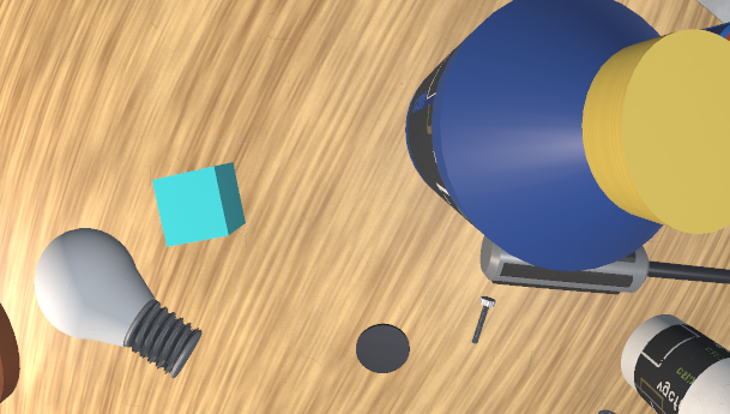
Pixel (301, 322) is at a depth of 0.218m.
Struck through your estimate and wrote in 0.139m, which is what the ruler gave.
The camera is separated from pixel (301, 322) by 0.139m.
